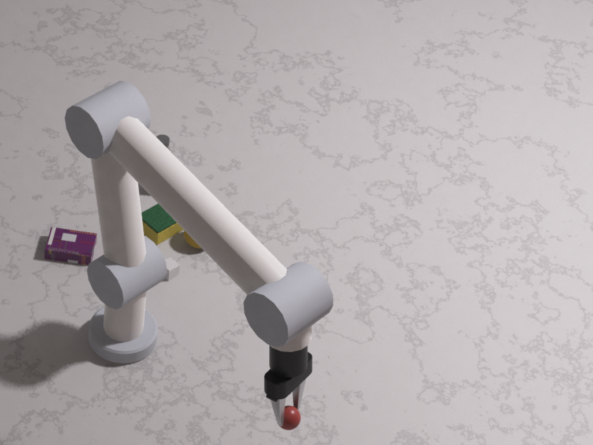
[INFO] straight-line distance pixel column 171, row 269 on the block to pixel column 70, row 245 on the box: 0.21 metres
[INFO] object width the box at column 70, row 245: 0.1 metres
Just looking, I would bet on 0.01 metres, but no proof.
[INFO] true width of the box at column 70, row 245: 0.1 metres
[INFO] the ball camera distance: 2.52 metres
